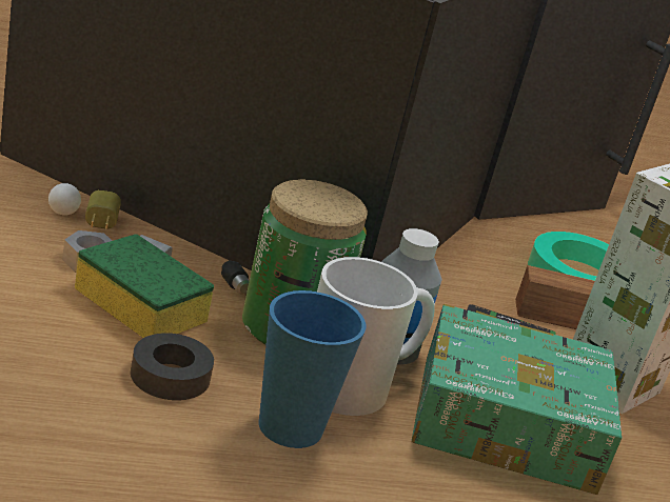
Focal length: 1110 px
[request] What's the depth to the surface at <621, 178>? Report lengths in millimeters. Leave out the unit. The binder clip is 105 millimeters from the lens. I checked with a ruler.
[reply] 1444
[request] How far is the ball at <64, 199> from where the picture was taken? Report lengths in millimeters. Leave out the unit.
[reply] 1015
